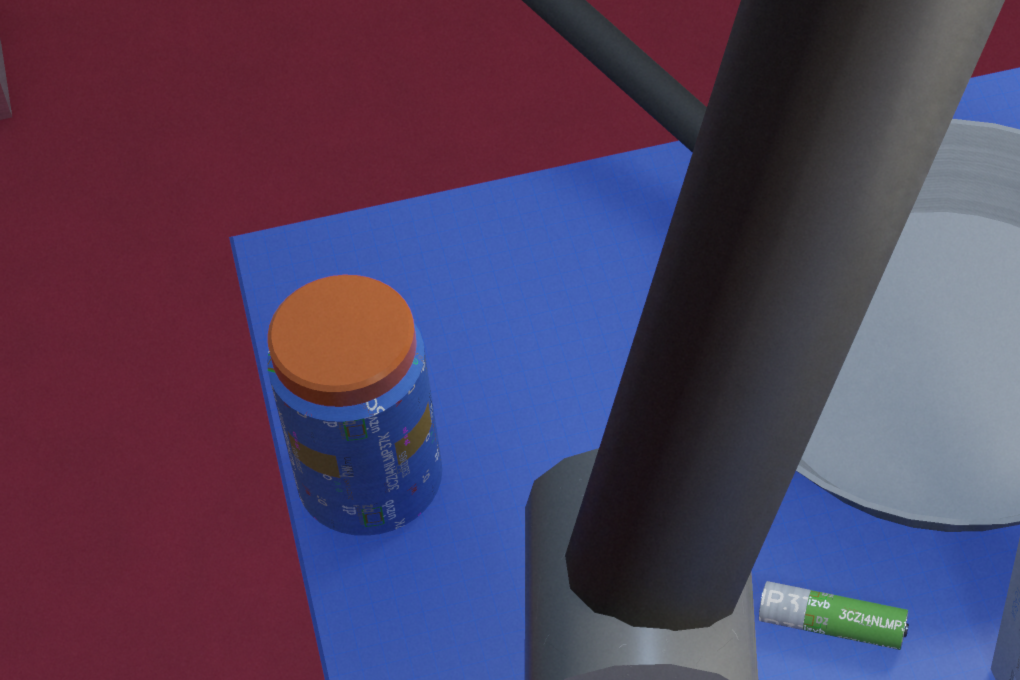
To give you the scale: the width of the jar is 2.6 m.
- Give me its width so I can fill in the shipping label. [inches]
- I think there's been a mix-up: it looks like 2.6 inches, not 2.6 m.
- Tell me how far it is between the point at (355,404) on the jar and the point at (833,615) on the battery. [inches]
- About 9.1 inches
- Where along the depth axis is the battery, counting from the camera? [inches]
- About 40.5 inches
